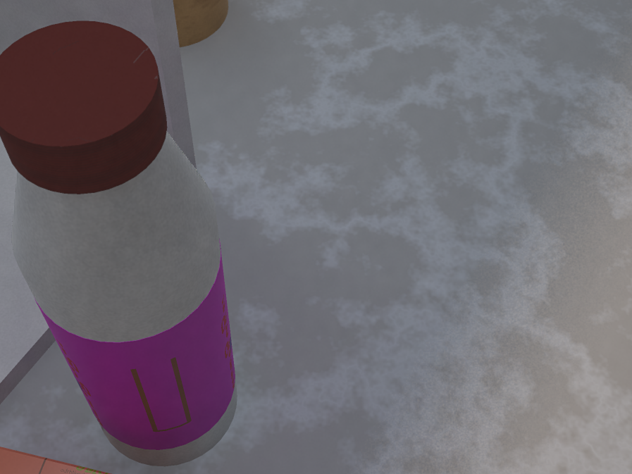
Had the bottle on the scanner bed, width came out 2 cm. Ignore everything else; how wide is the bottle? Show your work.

Real size = 2.0 cm (as stated)
No estimate is needed, so the answer is 2.0 cm.
